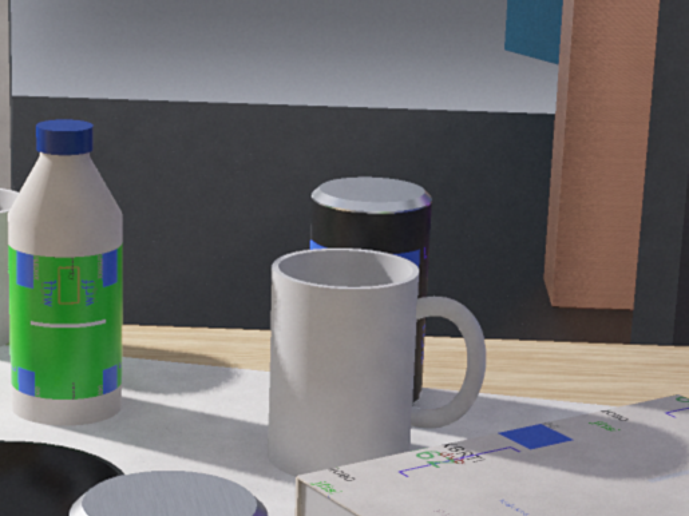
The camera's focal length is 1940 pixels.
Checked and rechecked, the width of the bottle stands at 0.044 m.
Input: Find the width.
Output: 0.044 m
